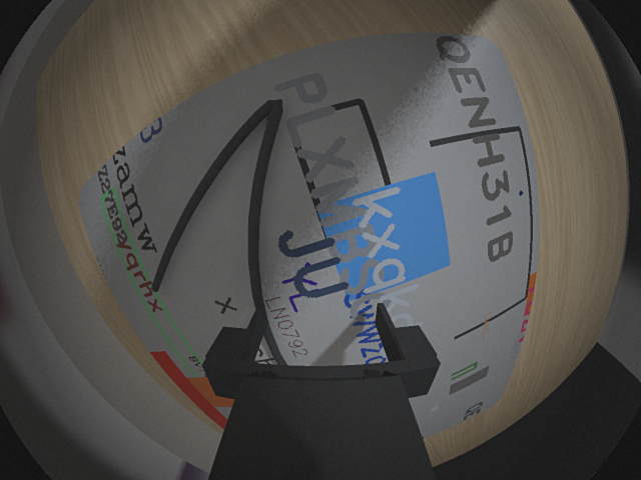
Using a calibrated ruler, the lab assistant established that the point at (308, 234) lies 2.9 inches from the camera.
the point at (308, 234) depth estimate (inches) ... 2.9
